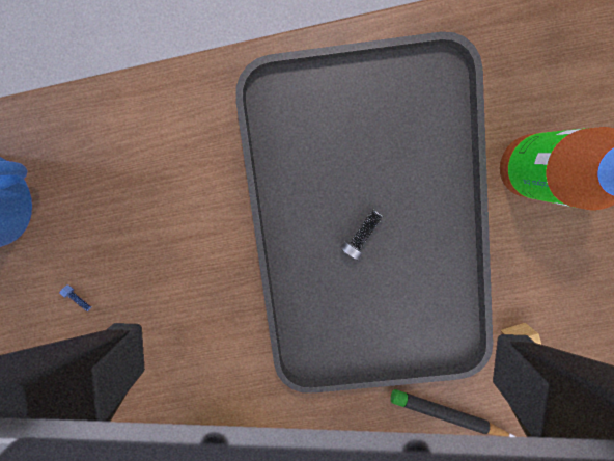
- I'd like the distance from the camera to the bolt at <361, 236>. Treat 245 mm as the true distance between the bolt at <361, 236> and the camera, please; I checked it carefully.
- From what you told me, 245 mm.
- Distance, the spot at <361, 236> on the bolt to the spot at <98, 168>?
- I get 175 mm.
